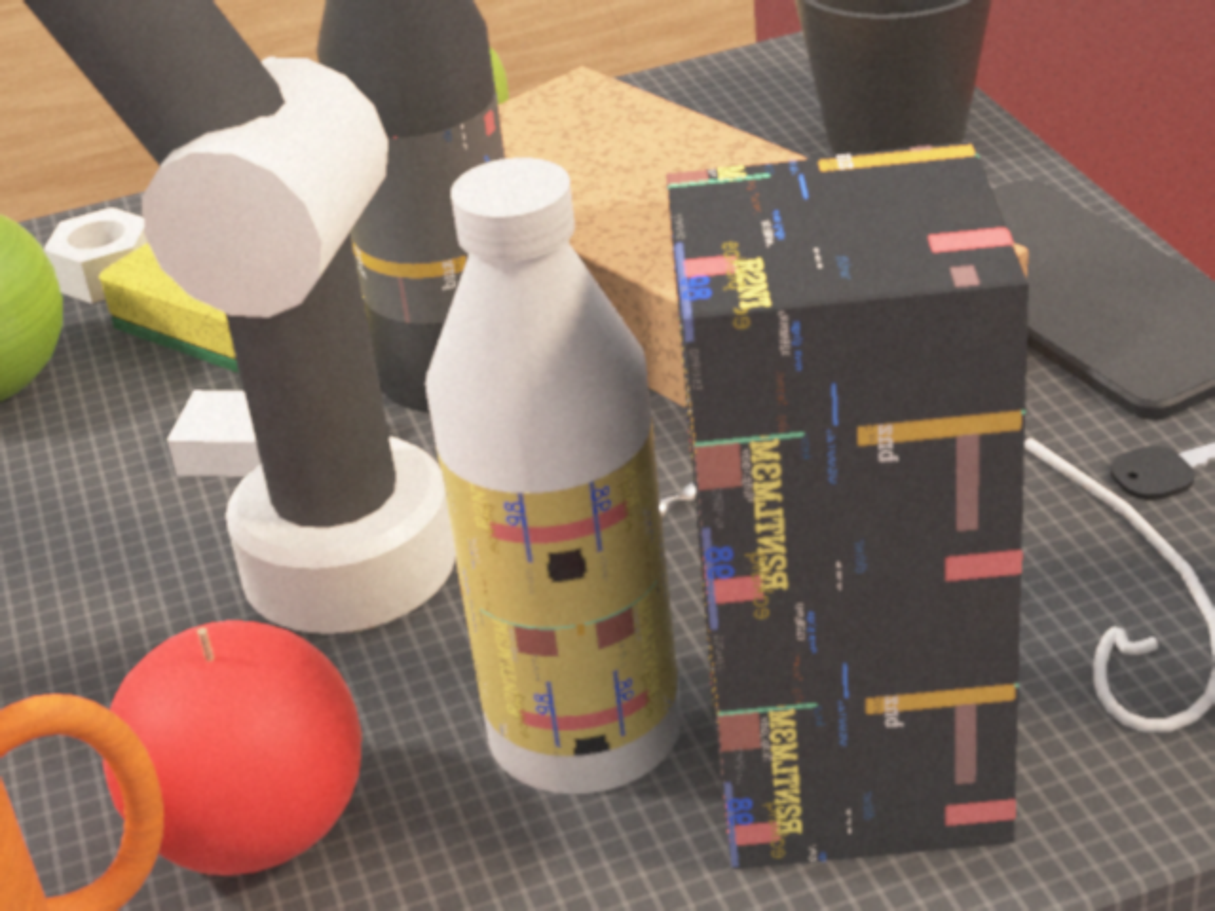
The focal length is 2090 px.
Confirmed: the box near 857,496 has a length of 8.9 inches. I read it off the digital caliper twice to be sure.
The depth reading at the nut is 39.8 inches.
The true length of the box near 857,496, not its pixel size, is 8.9 inches.
